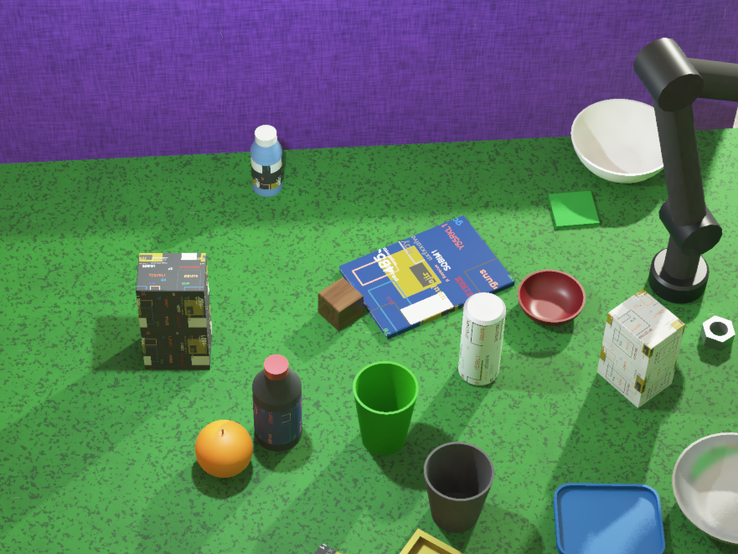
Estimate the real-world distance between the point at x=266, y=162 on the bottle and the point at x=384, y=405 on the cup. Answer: Approximately 1.4 ft.
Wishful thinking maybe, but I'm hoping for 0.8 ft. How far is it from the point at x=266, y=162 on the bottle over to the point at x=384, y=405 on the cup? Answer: roughly 1.4 ft
